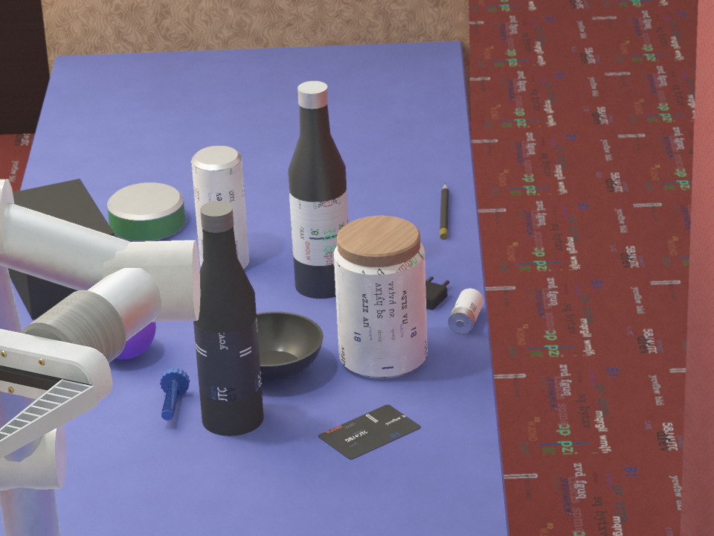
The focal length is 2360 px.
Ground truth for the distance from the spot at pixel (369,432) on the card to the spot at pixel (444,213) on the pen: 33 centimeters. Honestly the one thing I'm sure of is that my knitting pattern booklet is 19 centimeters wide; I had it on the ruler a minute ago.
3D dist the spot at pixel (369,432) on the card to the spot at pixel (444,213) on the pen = 33 centimeters
